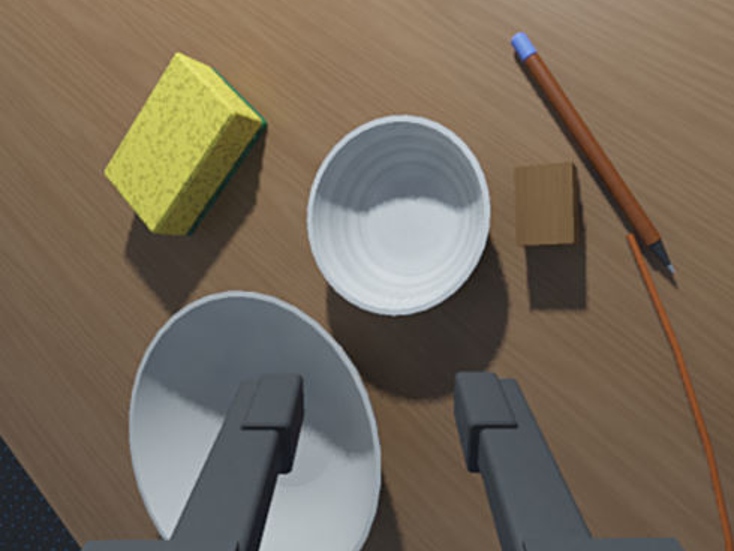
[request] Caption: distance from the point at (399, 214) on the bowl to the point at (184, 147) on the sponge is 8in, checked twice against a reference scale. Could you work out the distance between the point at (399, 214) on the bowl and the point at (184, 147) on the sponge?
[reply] According to the information above, 8in.
